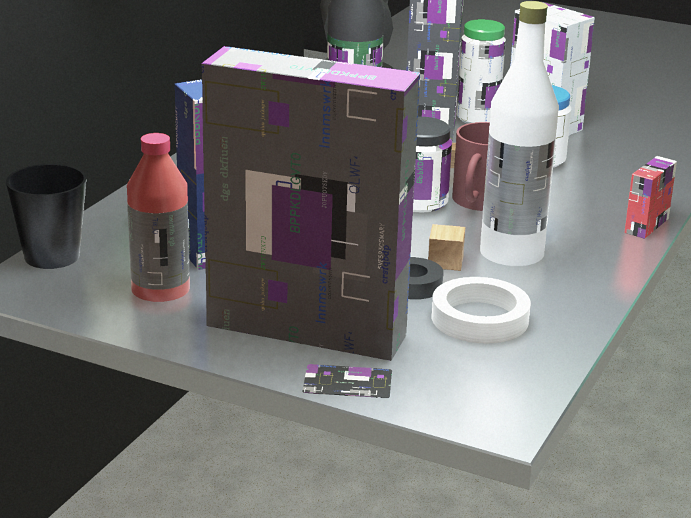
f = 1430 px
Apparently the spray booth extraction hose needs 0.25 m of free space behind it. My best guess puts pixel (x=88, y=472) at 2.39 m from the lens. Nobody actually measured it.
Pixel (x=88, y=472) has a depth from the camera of 2.49 m.
